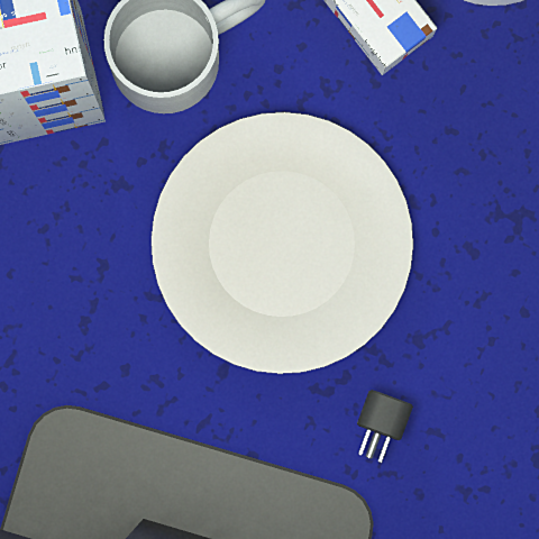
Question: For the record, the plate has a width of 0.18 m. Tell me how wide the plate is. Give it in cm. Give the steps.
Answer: Physical span ≈ 18.0 cm (your figure)
Answer: 18.0 cm
